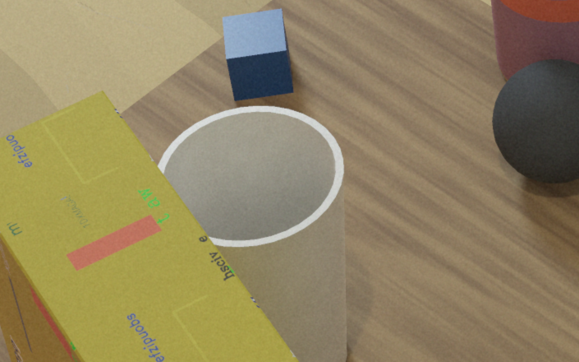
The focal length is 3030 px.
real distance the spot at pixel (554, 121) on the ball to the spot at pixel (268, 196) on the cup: 12 centimeters.
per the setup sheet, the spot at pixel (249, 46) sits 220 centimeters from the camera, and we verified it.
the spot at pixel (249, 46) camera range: 220 centimeters.
